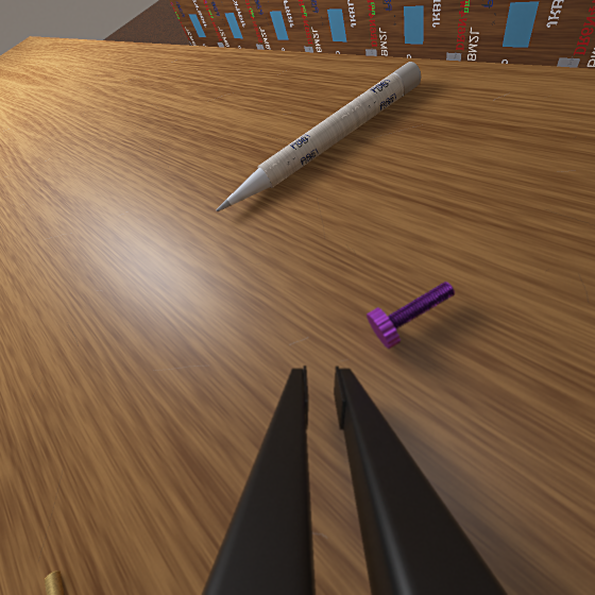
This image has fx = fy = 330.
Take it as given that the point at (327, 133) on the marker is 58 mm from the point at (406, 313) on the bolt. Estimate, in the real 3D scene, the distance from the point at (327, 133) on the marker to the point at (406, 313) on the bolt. Straight line: 58 mm.
